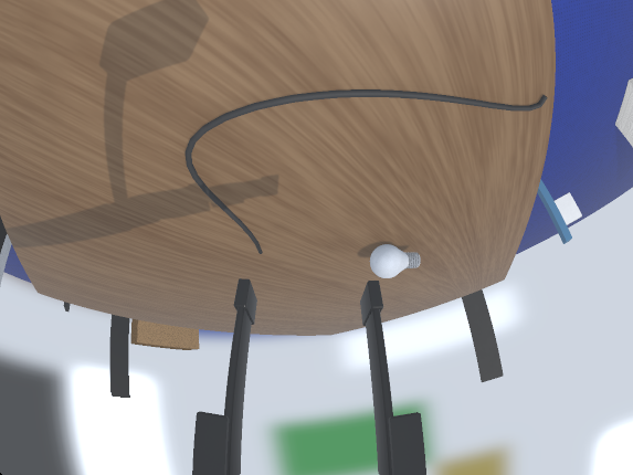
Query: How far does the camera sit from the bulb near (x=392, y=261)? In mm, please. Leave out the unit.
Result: 331
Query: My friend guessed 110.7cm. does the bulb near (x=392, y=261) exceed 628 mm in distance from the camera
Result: No.
